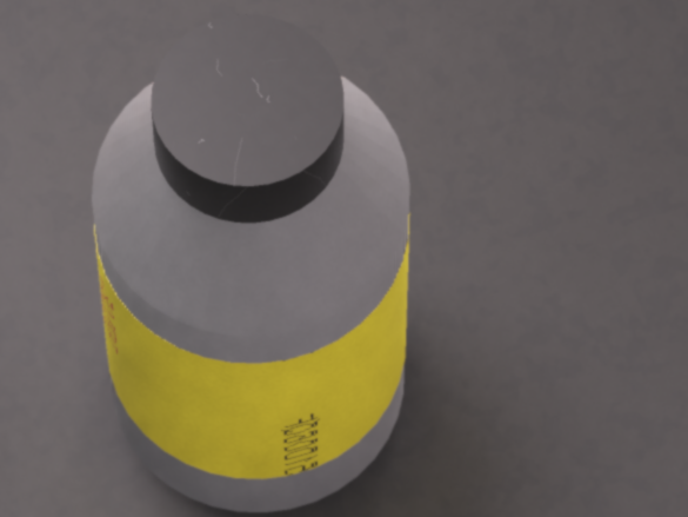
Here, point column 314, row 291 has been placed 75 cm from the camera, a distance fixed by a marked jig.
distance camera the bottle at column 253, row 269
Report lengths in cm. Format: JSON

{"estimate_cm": 74.5}

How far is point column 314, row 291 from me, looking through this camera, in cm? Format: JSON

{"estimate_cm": 75}

